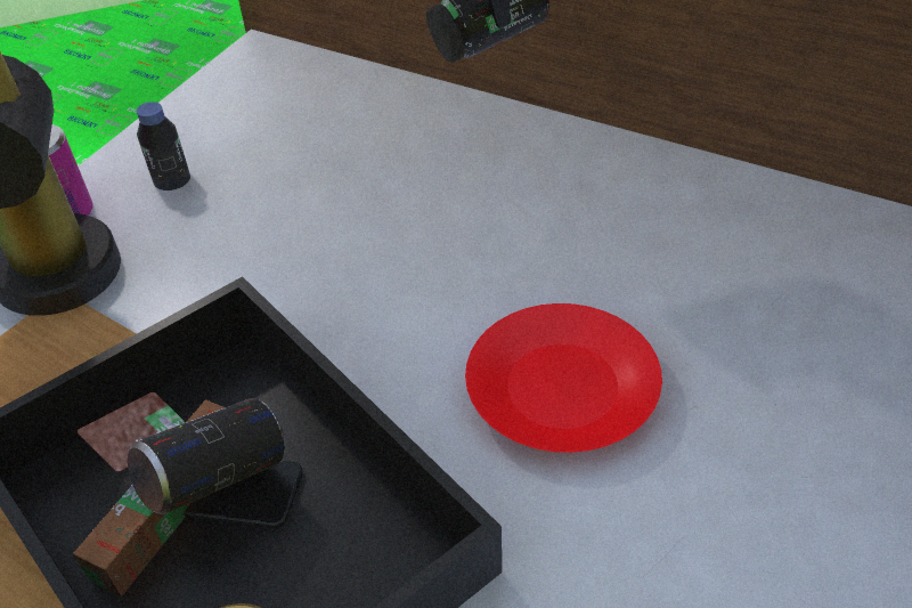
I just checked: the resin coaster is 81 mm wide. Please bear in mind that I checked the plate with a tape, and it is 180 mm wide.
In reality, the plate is 180 mm wide.
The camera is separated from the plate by 921 mm.
